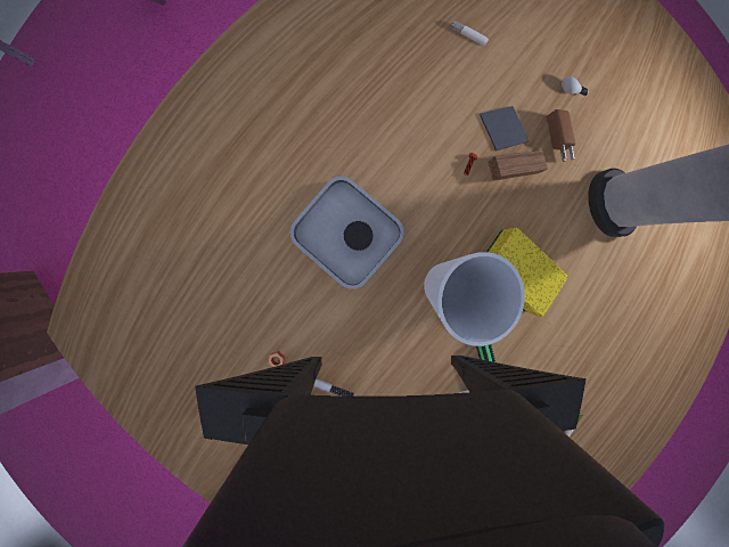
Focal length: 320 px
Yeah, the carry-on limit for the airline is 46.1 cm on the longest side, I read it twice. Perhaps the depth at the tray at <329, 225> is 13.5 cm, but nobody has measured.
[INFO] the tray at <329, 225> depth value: 33.2 cm
